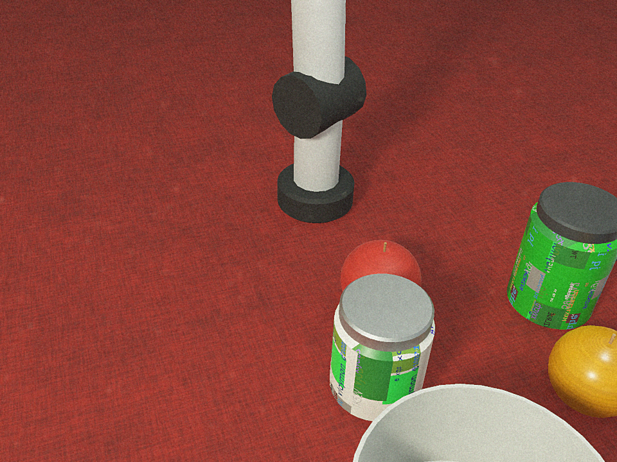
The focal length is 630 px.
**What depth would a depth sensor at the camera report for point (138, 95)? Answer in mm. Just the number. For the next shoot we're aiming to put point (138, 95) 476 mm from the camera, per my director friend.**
980

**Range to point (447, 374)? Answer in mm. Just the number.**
577

